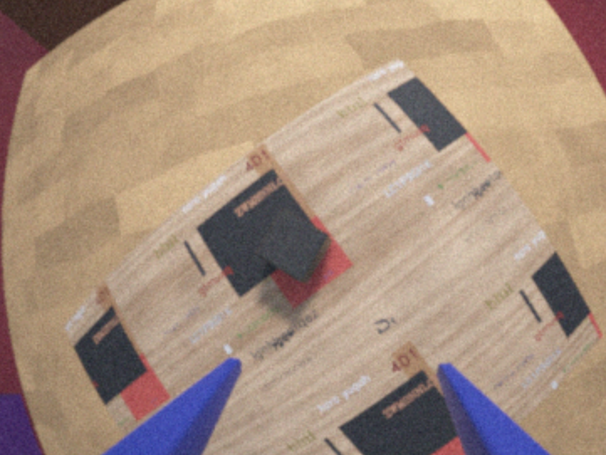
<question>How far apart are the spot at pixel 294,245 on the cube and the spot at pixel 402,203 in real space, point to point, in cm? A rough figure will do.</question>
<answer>10</answer>
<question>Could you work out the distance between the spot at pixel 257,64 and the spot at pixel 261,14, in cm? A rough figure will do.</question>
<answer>8</answer>
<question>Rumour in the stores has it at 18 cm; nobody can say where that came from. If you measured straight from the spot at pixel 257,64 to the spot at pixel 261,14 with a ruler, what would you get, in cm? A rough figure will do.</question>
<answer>8</answer>
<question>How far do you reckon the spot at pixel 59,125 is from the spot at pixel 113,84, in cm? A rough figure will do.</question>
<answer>11</answer>
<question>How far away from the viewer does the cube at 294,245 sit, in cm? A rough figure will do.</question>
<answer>23</answer>
